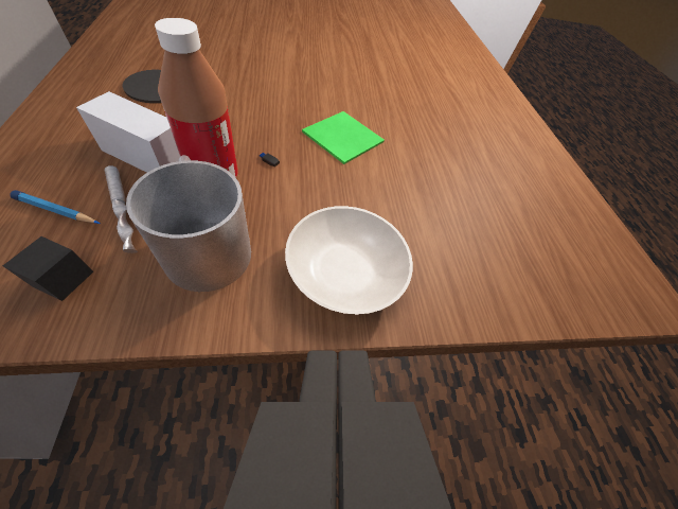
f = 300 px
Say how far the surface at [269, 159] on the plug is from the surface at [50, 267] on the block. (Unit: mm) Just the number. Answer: 245
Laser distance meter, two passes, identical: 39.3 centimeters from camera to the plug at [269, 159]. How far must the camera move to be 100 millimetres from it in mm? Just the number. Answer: 293
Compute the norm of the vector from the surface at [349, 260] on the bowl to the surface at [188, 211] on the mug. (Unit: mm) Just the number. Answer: 170
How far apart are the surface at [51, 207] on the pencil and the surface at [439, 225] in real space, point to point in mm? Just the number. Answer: 420
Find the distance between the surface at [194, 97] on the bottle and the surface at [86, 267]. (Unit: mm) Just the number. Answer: 180
